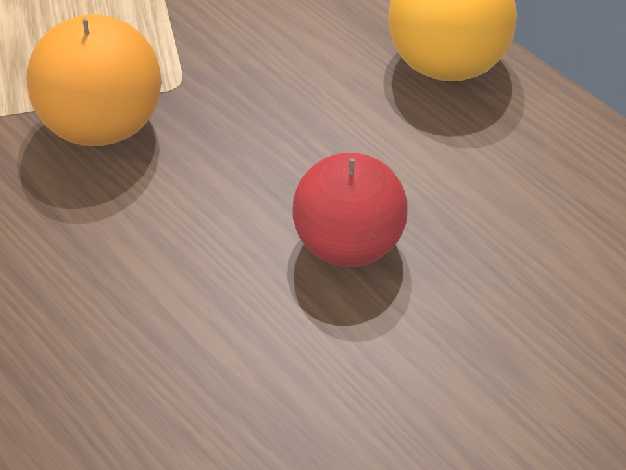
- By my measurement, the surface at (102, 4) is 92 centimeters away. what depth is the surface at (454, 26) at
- about 81.7 centimeters
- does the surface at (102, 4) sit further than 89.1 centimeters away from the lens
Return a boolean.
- true
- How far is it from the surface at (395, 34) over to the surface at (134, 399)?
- about 29.2 centimeters
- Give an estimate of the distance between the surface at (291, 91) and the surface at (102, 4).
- about 15.6 centimeters
